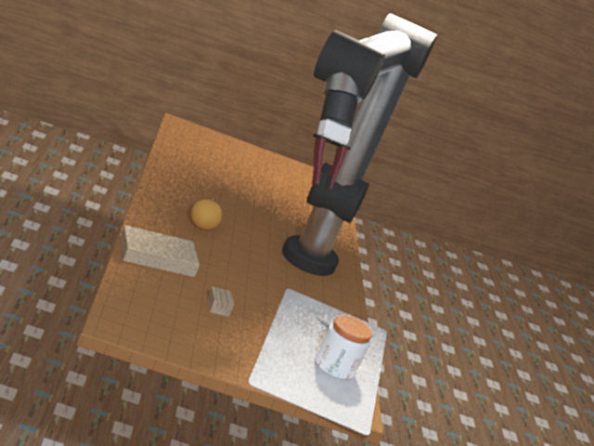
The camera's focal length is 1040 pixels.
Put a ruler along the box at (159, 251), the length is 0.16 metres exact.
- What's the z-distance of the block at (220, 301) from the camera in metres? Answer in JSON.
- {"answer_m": 2.05}
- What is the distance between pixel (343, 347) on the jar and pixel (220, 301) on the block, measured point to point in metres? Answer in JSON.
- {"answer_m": 0.26}
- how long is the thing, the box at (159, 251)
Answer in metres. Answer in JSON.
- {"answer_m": 0.16}
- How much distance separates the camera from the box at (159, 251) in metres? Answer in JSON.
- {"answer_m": 2.14}
